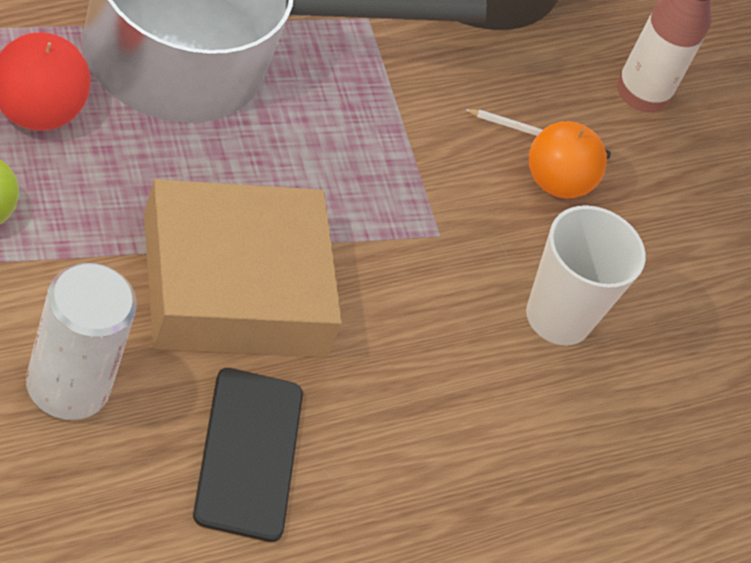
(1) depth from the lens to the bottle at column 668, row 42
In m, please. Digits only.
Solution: 2.08
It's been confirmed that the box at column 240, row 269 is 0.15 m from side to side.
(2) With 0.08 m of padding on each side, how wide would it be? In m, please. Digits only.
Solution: 0.31
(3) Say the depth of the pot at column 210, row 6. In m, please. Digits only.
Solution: 2.09
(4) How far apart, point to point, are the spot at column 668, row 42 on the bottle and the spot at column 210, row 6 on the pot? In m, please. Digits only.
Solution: 0.41
